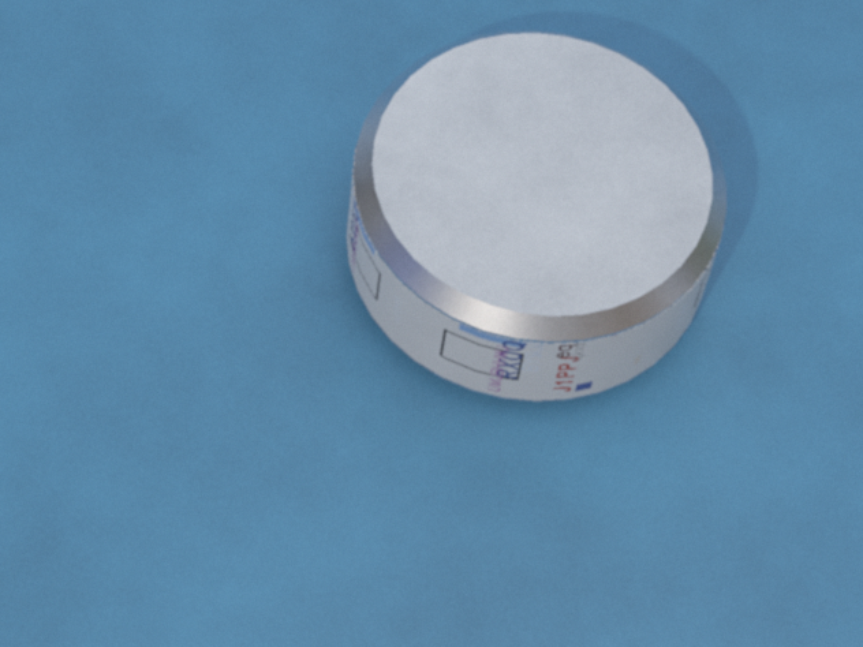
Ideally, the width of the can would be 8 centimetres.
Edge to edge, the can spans 8.3 centimetres.
